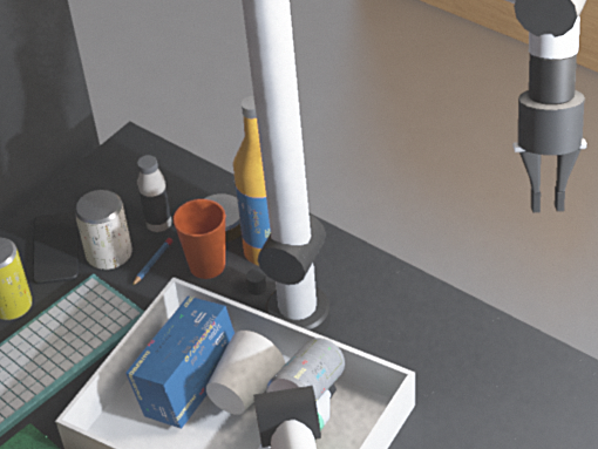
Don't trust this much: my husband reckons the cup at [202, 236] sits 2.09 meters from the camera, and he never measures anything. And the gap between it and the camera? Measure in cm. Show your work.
Physical span: about 12.0 cm
Opposite edges: (199, 199), (199, 277)
Span in the image = 277 - 199 = 78 px
Focal length: about 1410 px
Depth = focal length * physical span / span in the image = 1410 * 12.0 / 78 = 216.9 cm
